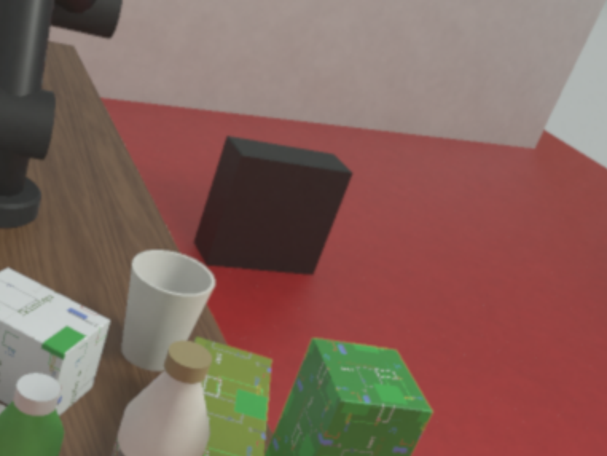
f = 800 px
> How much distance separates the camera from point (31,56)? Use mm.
941
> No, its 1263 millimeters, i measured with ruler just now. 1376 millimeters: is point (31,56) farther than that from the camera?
Nope
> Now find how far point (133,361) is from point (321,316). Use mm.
2207
